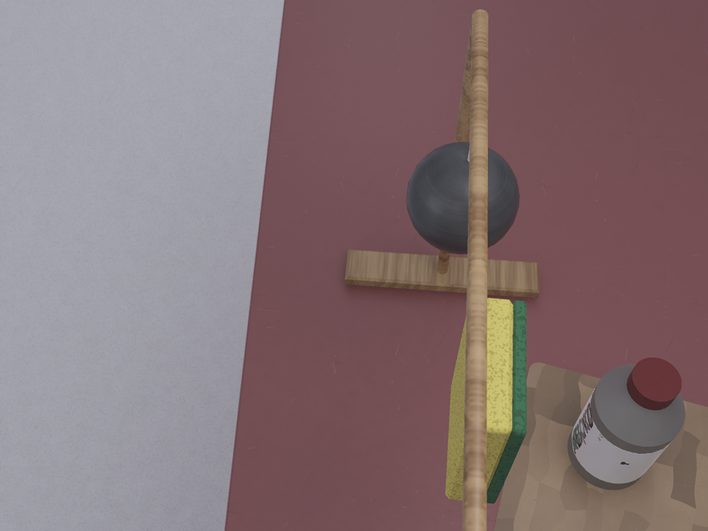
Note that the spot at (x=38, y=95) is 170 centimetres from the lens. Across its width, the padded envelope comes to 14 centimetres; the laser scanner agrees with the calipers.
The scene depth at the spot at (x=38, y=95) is 170 centimetres.
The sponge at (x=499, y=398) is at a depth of 32 centimetres.
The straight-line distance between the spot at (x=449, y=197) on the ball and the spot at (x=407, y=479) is 22 centimetres.
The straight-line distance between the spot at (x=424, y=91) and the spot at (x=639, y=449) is 38 centimetres.
